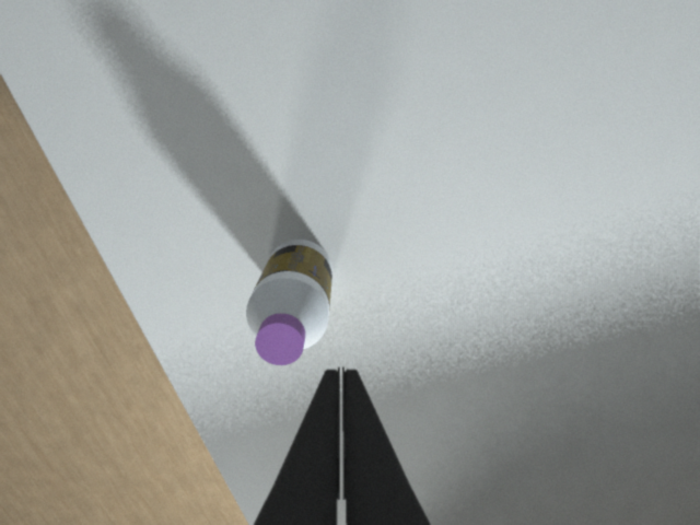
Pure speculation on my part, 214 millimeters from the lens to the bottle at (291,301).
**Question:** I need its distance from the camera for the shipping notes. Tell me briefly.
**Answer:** The camera is 279 millimeters from the bottle at (291,301).

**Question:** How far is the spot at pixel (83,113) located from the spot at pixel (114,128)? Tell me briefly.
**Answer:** 24 millimeters

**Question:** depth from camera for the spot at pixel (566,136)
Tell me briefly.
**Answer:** Roughly 339 millimeters.

